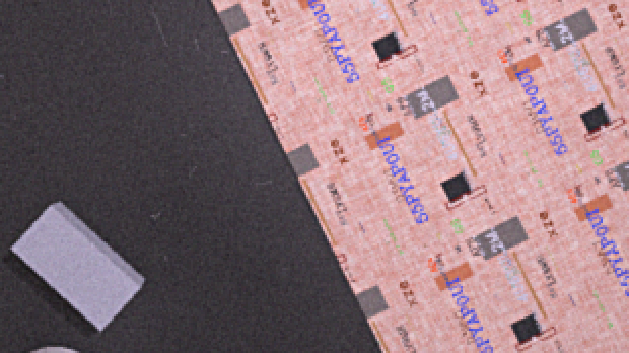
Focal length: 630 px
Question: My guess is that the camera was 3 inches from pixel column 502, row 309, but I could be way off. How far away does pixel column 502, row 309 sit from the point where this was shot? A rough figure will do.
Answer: 48 inches from the camera.

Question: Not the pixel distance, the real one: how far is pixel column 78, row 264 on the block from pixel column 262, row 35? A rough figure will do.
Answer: Estimated: 36 inches.

